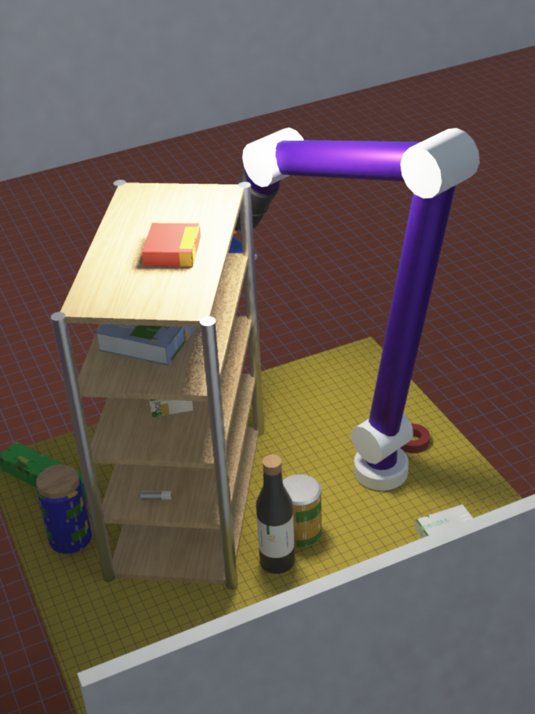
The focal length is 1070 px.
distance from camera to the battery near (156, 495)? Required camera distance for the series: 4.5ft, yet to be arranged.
5.7ft.

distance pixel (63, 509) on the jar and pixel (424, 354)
6ft.

